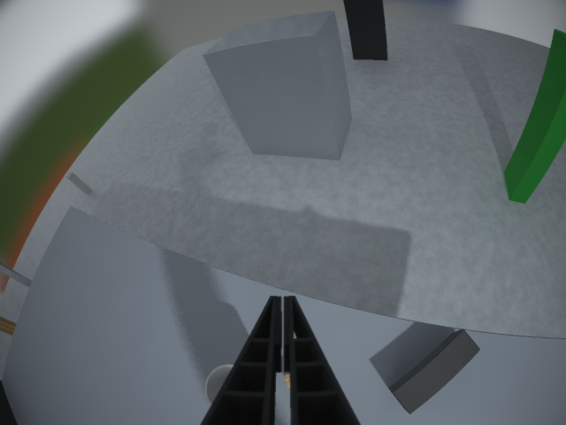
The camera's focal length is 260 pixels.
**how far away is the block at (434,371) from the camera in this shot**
245 mm.

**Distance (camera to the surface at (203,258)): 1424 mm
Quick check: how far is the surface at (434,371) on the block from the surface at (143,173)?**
2444 mm.

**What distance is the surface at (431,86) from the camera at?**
1729 mm.

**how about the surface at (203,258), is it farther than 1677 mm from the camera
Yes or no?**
No.

